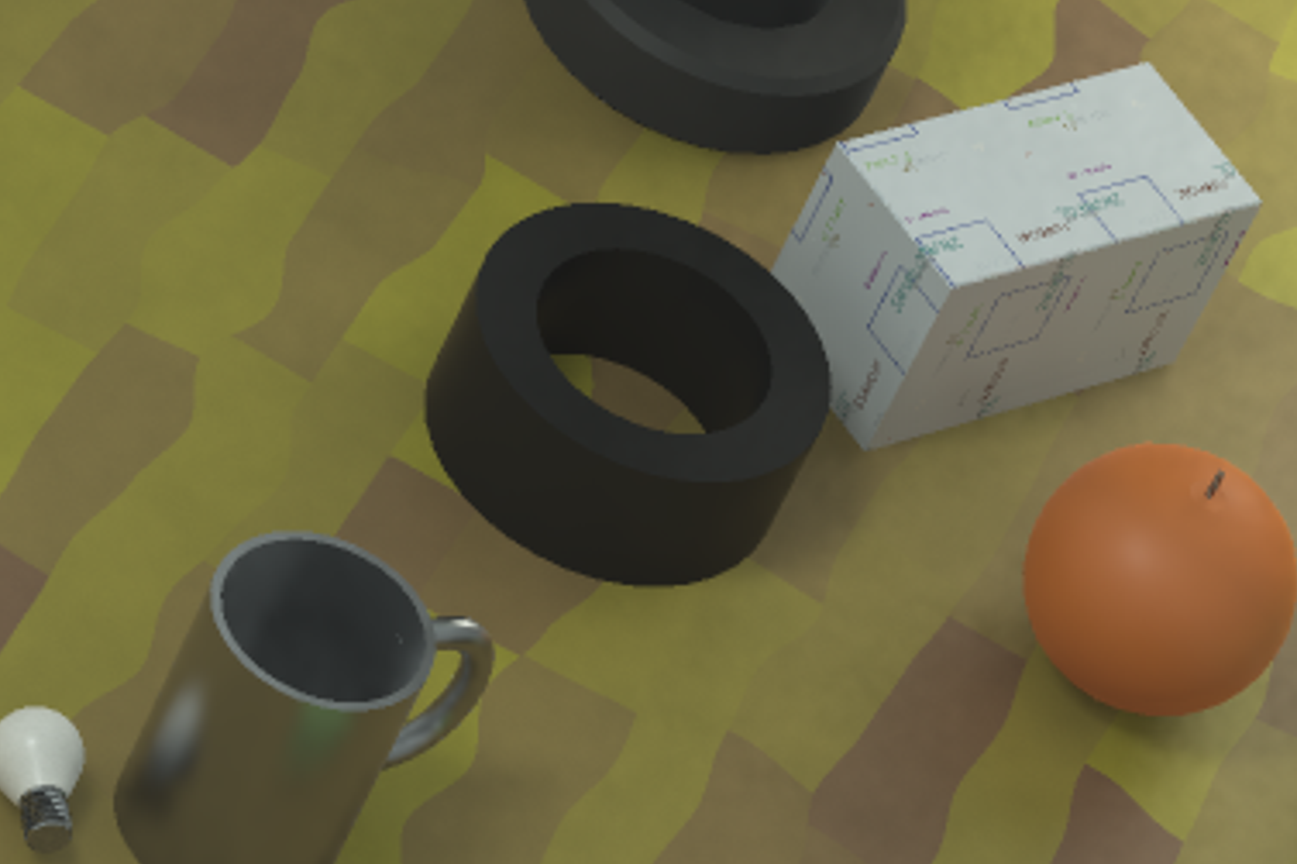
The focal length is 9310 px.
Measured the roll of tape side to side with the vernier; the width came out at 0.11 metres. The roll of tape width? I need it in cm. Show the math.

Actual span ~ 11.0 cm (given)
No estimate is needed, so the answer is 11.0 cm.
